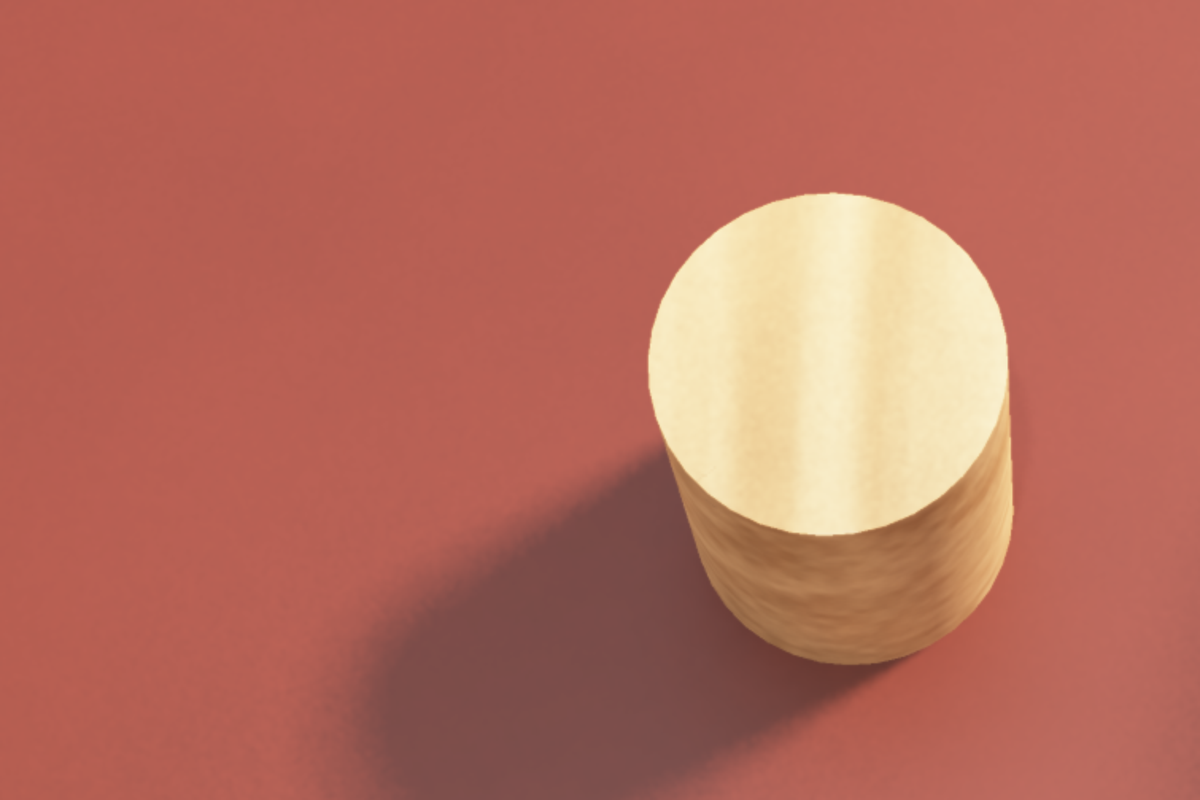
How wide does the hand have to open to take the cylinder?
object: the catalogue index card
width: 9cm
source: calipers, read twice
Just about 2.6cm.
